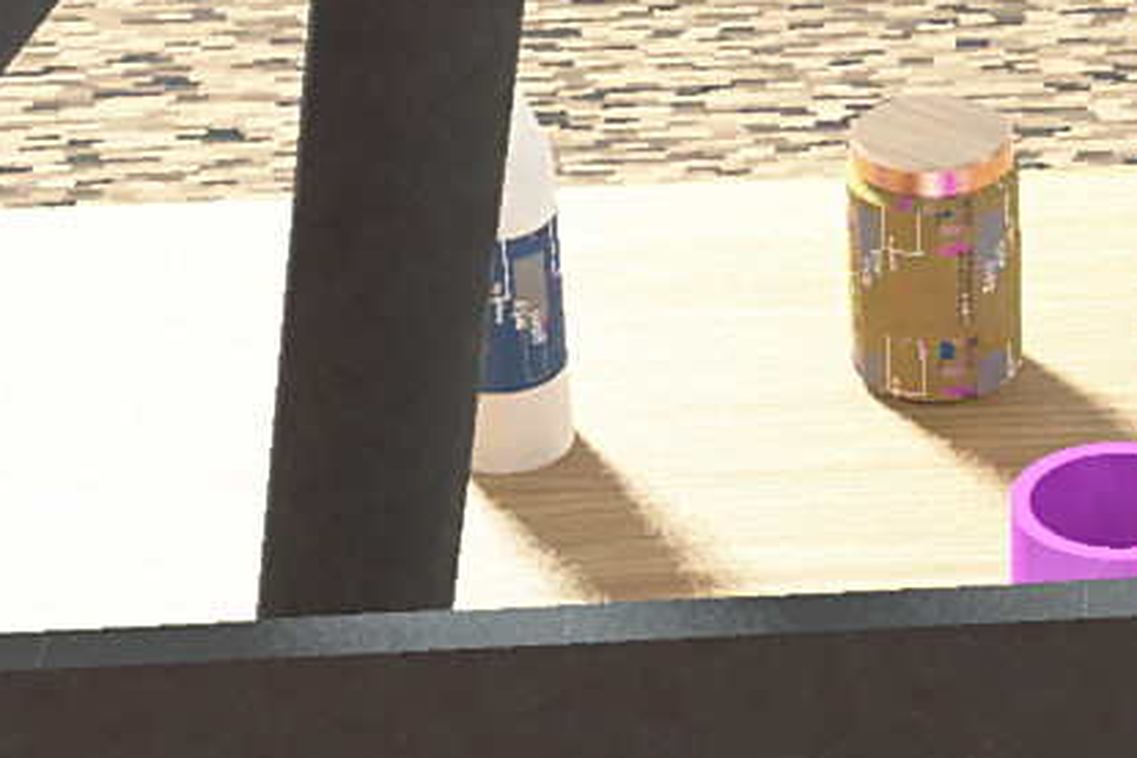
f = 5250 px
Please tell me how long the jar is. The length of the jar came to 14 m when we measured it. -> I think there's been a mix-up: it looks like 14 centimetres, not 14 m.
